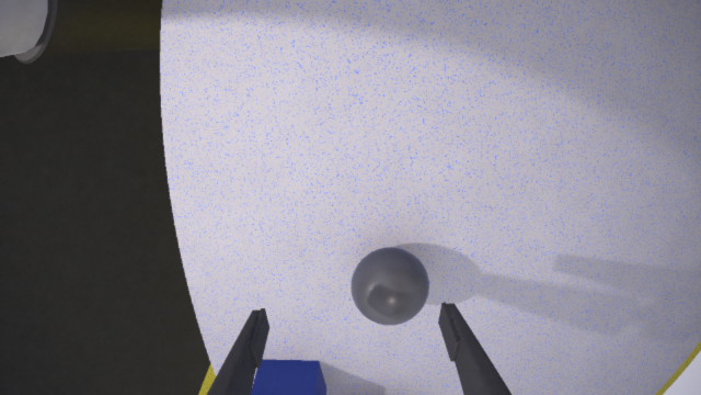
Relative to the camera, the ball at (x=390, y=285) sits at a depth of 7.8 inches.
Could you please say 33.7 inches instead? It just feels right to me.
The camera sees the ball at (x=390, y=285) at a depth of 7.8 inches.
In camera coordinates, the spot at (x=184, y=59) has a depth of 7.4 inches.
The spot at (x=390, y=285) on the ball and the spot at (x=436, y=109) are 4.6 inches apart.
